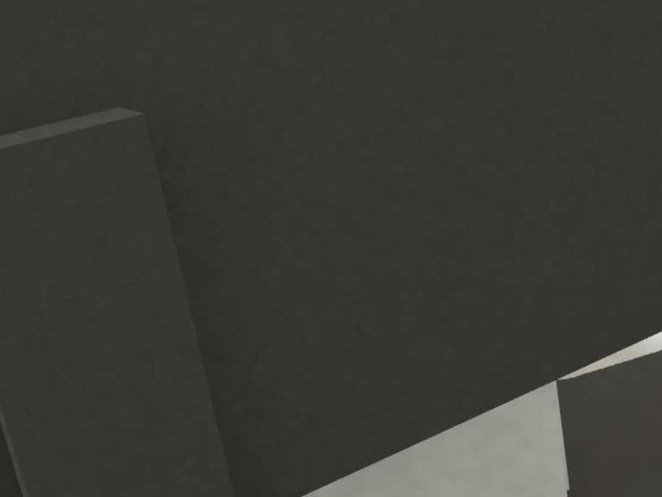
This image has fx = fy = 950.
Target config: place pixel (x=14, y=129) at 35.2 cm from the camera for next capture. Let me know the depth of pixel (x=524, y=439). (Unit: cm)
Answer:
47.4 cm
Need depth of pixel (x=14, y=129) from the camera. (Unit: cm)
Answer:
26.4 cm
